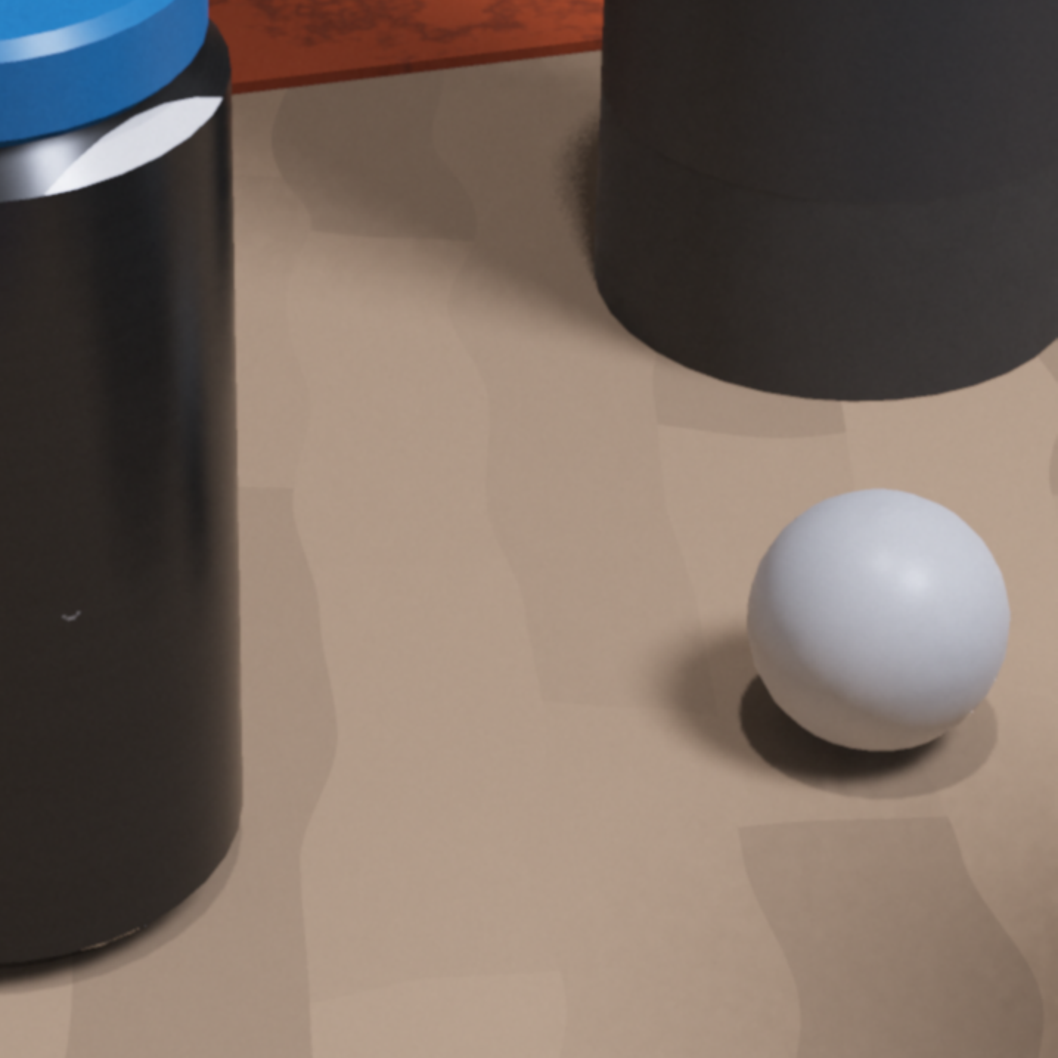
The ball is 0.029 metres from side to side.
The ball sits 0.453 metres from the camera.
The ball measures 0.029 metres across.
